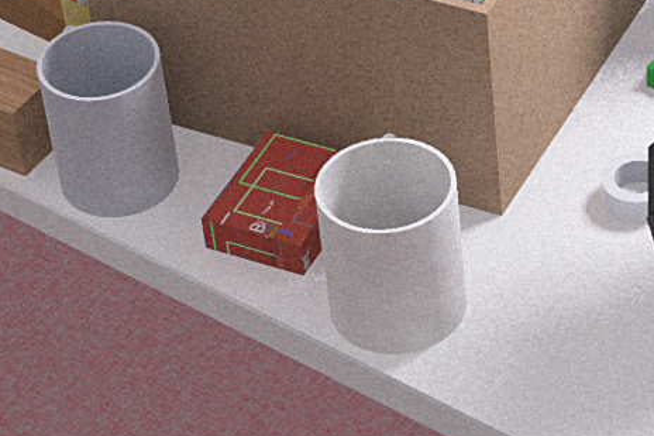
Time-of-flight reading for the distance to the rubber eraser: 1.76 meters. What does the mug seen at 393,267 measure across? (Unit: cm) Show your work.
Depth ≈ 194.2 cm
Opposite edges: (323, 252), (459, 235)
Size in pixels = √((459 - 323)² + (252 - 235)²) = 137 px
Focal length ≈ 3150 px
Physical size = depth × size in pixels / focal length = 194.2 × 137 / 3150 = 8.4 cm
